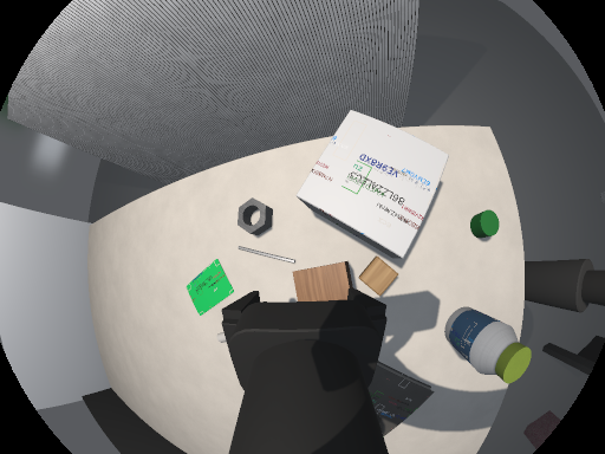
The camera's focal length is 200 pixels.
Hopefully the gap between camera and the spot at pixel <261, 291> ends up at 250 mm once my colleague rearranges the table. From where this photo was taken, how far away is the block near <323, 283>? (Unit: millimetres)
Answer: 172
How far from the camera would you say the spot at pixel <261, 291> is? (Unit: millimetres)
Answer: 239
